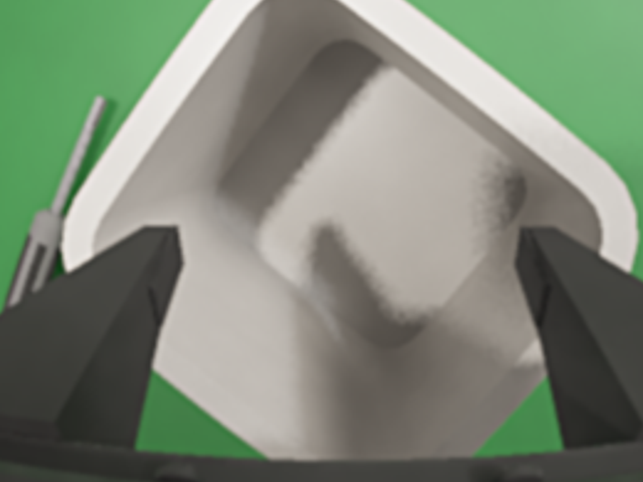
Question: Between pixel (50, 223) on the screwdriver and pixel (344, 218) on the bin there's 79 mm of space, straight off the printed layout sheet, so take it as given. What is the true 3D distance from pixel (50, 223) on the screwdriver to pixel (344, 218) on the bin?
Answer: 79 mm

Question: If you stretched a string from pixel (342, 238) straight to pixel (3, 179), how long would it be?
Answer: About 101 mm

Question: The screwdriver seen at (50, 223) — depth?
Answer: About 167 mm

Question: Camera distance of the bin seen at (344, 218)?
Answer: About 163 mm

